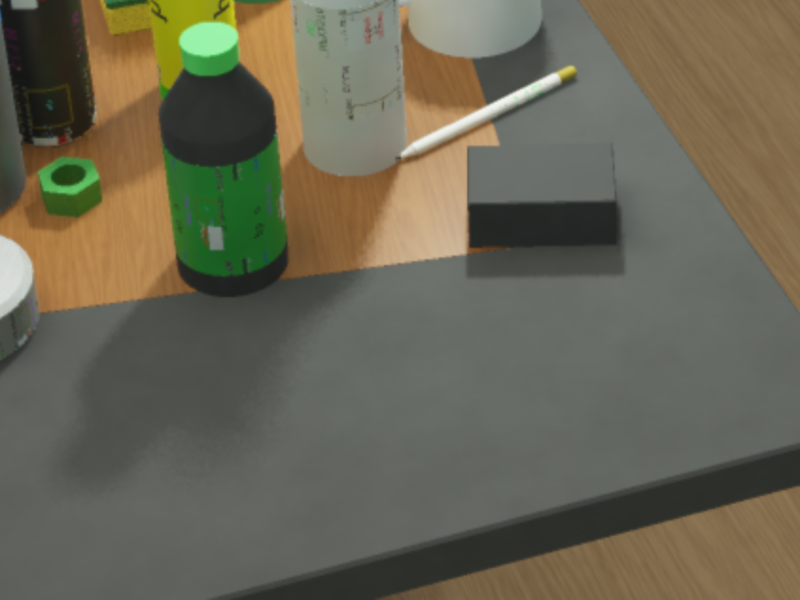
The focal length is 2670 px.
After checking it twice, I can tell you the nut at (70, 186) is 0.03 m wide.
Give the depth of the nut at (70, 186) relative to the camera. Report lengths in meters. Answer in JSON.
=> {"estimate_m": 1.41}
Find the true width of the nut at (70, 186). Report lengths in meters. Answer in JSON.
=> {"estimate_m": 0.03}
